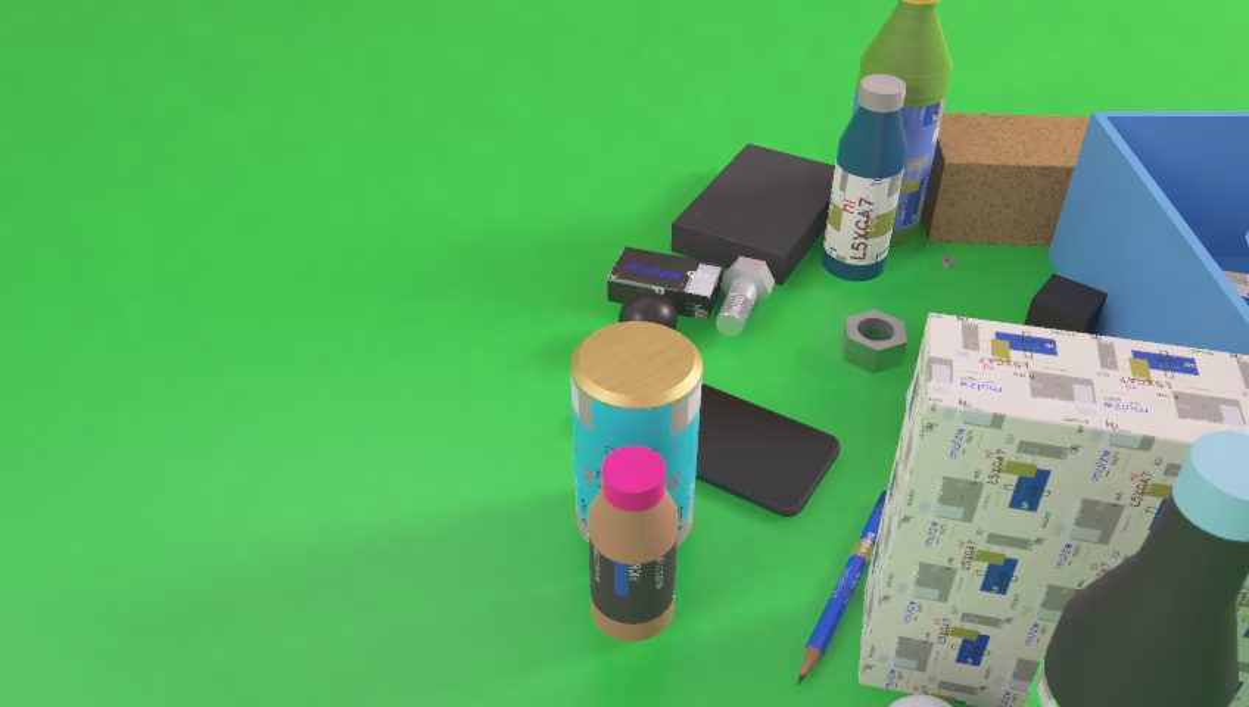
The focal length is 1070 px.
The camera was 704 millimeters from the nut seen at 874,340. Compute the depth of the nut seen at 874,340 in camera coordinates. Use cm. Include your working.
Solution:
Depth ≈ 70.4 cm (as stated)
No estimate is needed, so the answer is 70.4 cm.
